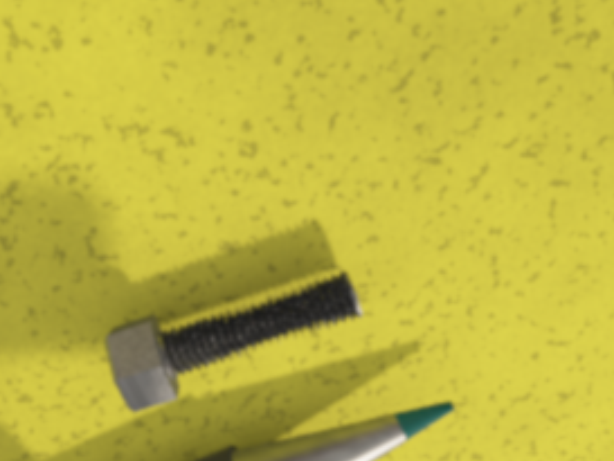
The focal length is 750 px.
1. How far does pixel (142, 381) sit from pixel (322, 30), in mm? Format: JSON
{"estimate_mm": 41}
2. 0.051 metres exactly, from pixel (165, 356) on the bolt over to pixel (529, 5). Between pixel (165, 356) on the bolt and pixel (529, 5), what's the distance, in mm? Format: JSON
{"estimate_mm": 51}
